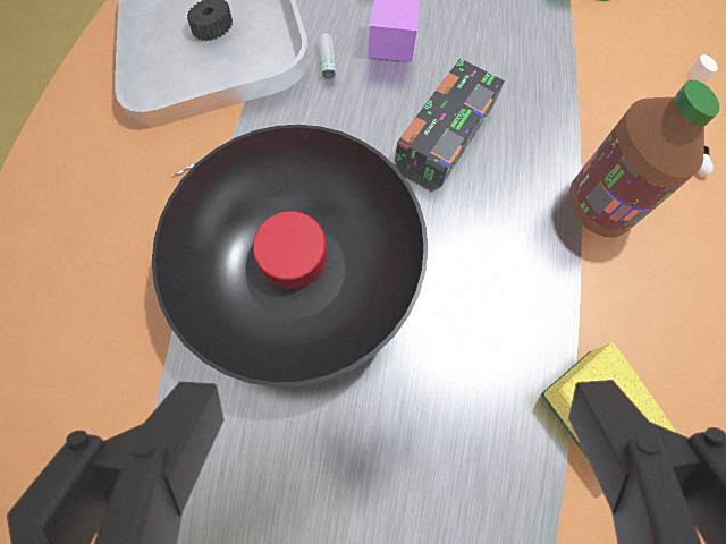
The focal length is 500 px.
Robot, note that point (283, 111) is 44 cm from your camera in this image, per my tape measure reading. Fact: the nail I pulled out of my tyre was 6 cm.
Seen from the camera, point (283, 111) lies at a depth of 44 cm.
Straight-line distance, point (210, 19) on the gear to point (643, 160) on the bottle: 42 cm.
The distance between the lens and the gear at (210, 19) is 45 cm.
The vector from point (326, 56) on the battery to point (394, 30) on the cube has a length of 7 cm.
